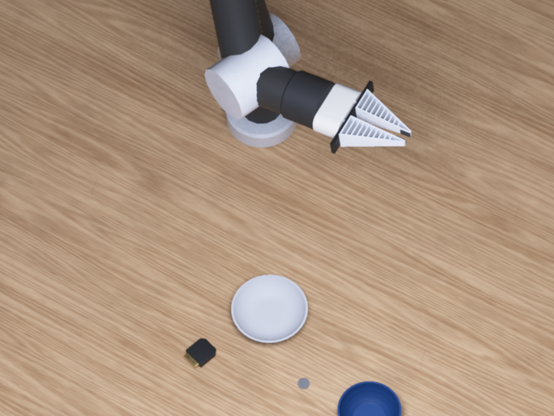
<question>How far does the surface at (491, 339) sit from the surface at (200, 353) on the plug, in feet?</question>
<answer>1.4 feet.</answer>
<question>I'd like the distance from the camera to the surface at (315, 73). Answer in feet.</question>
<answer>14 feet.</answer>
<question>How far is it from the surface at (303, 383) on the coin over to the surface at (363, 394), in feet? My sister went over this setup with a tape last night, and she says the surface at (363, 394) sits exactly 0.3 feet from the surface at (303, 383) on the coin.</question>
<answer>0.3 feet.</answer>
